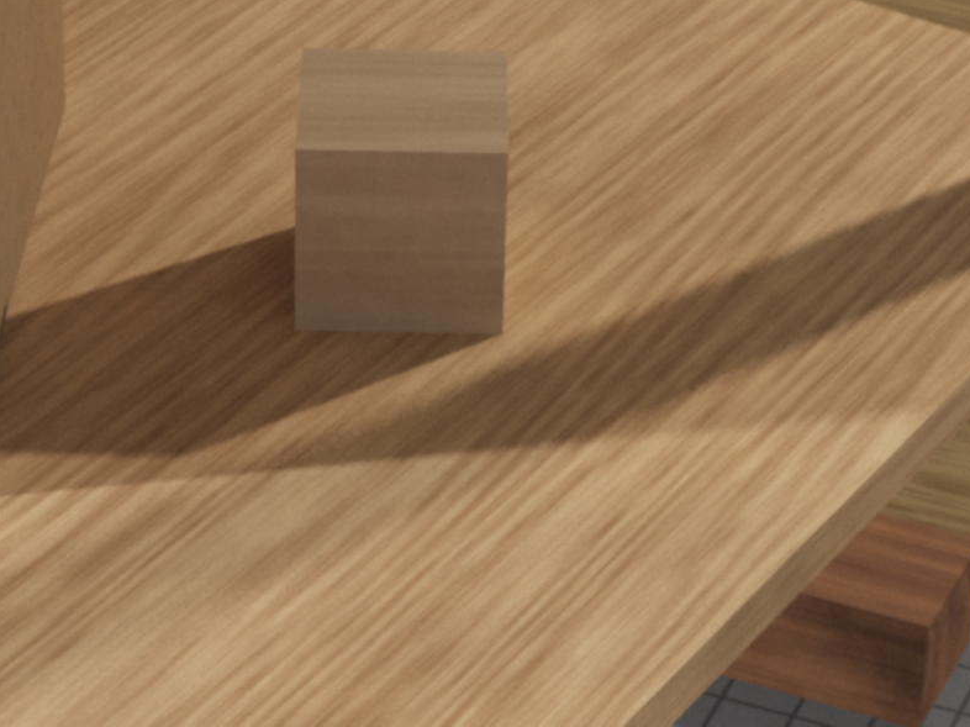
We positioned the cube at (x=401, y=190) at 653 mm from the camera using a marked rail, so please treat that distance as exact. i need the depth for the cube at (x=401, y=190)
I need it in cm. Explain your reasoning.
Depth = 65.3 cm, as given
Answer: 65.3 cm
